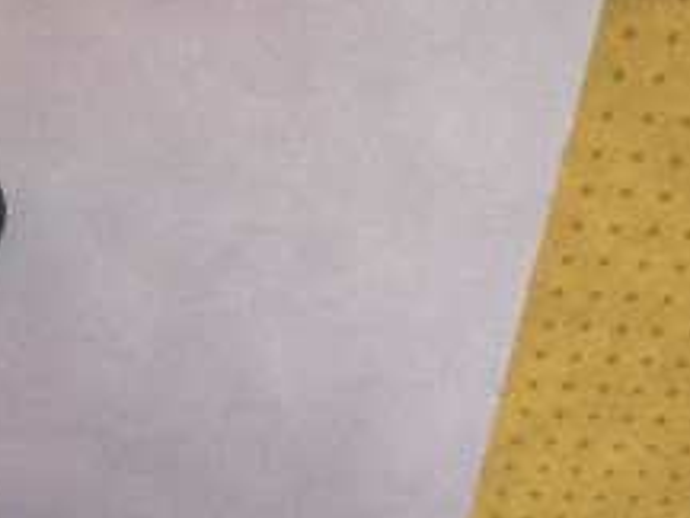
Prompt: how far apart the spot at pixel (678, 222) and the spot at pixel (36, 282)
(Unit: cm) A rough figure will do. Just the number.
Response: 98

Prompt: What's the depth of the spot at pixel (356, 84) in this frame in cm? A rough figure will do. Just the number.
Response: 54

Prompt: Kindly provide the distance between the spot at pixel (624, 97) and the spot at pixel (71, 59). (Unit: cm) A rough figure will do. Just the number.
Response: 88

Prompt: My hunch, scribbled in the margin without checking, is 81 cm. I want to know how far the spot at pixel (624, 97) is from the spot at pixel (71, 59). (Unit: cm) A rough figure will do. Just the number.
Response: 88

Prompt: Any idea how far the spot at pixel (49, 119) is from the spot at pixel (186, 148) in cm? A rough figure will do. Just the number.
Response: 7

